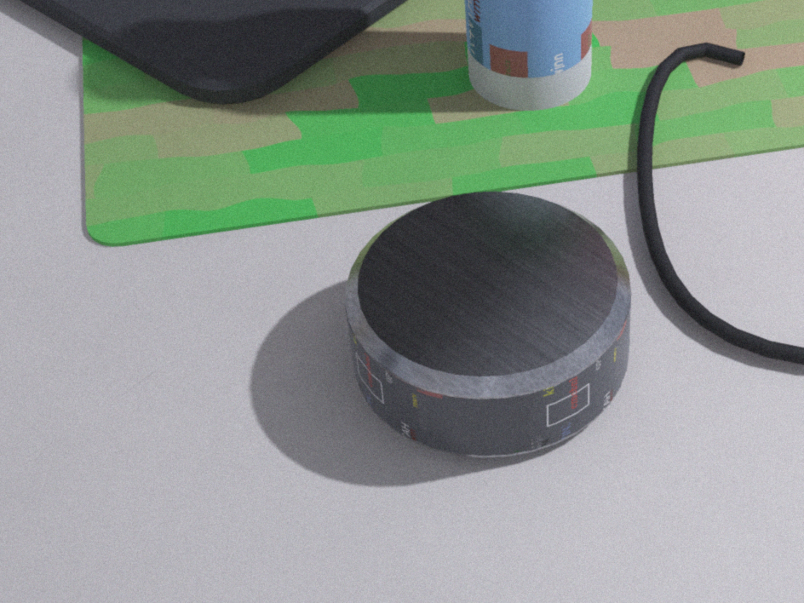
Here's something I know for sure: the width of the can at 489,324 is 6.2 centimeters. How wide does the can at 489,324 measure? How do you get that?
True span ≈ 6.2 cm, as given
No estimate is needed, so the answer is 6.2 cm.
